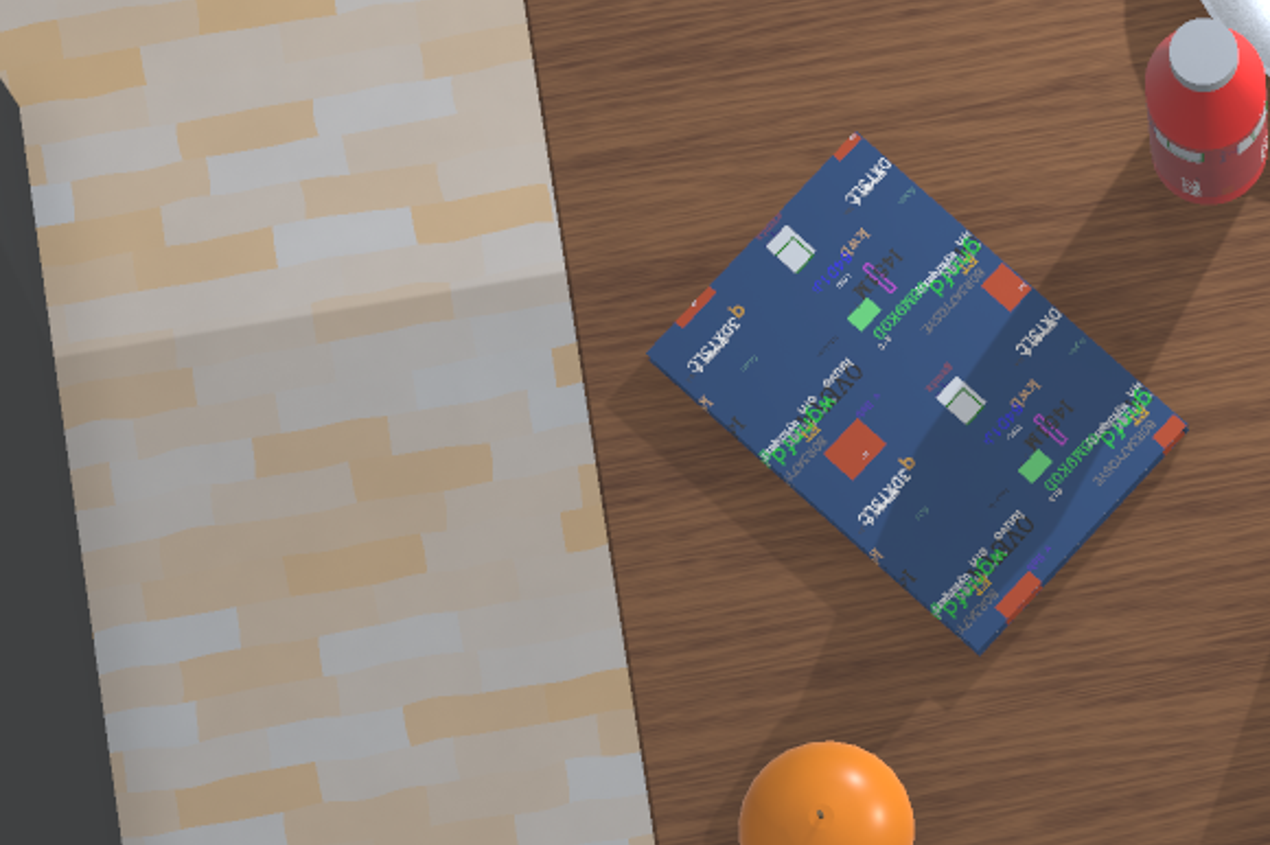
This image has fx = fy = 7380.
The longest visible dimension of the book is 0.21 metres.
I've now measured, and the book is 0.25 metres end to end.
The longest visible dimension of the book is 0.25 metres.
